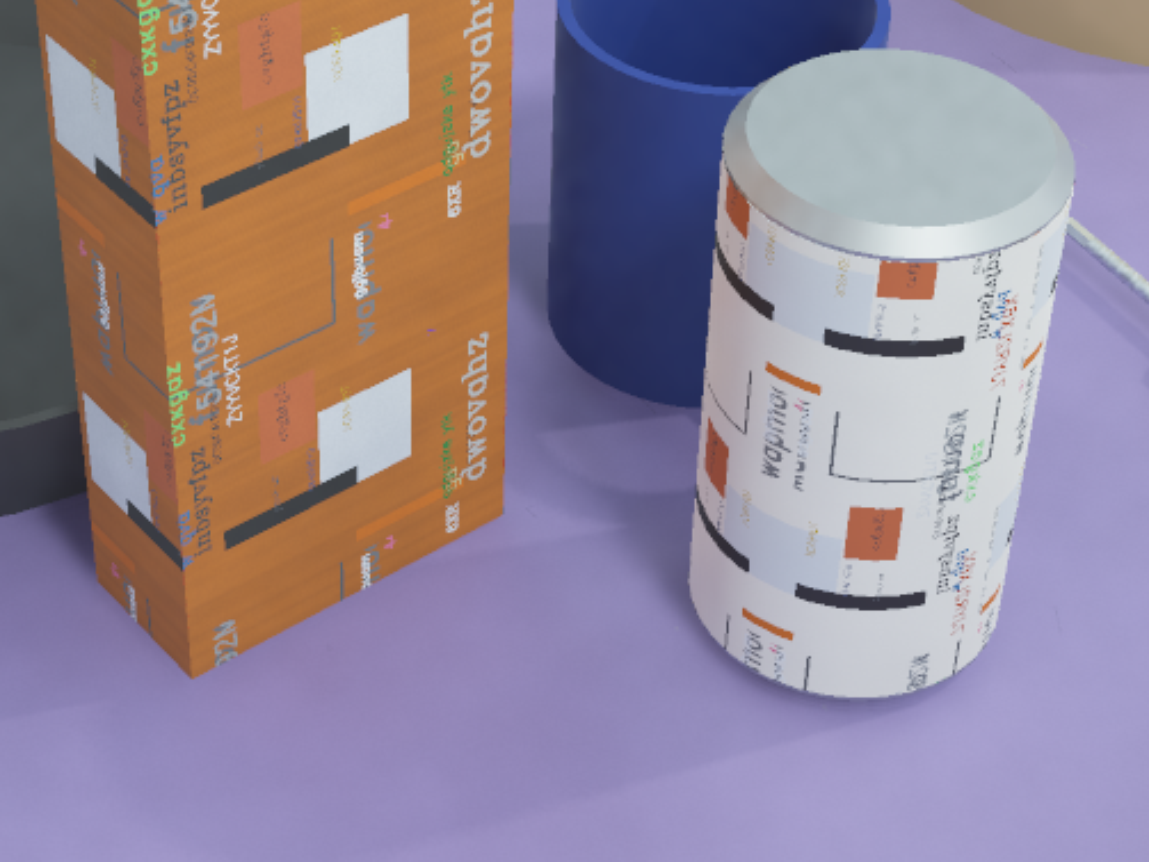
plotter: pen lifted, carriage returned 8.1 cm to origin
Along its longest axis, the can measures 13.2 cm.
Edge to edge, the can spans 6.4 cm.
